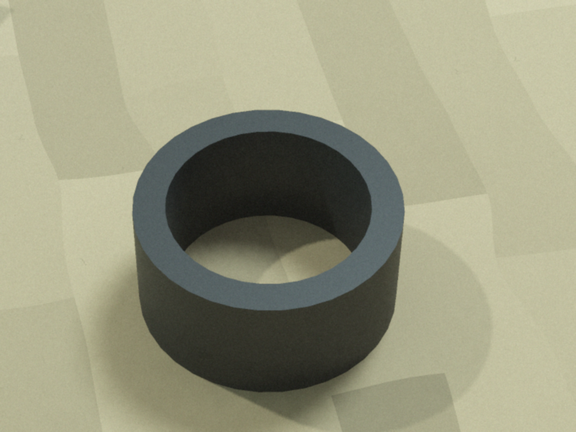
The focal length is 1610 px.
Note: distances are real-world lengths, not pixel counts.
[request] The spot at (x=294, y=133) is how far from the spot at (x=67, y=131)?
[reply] 11.7 cm
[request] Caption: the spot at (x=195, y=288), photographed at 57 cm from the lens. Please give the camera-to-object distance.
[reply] 57 cm
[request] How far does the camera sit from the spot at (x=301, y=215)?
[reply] 65.6 cm
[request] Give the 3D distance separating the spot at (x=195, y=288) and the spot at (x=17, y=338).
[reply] 8.6 cm
